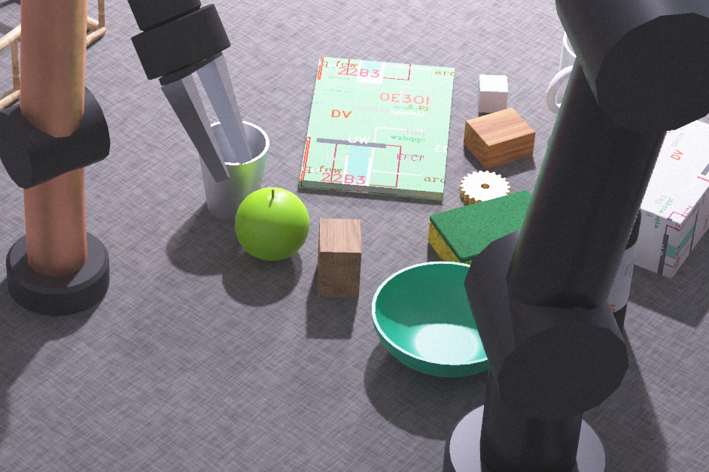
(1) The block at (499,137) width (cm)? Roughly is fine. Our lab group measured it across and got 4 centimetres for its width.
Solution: 4 centimetres.
